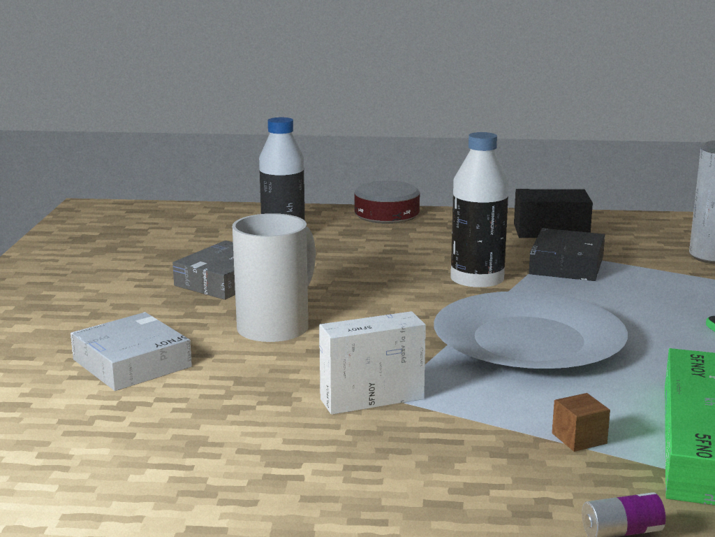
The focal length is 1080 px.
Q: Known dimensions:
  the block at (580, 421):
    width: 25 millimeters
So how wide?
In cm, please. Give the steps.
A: Real span = 2.5 cm (as stated)
No estimate is needed, so the answer is 2.5 cm.
